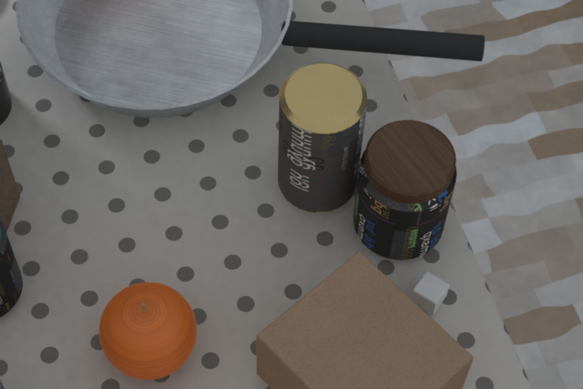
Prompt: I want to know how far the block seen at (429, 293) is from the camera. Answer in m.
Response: 0.918

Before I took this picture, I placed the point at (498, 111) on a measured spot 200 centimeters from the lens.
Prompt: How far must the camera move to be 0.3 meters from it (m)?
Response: 1.7

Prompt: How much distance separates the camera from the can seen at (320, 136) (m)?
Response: 0.884

